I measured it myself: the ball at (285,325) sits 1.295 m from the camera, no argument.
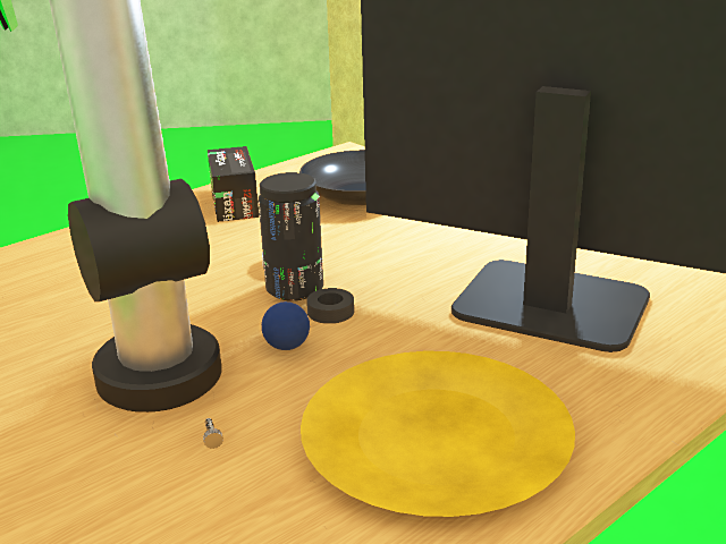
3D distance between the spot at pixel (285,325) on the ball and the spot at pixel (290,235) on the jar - 0.183 m.
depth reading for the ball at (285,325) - 1.295 m.
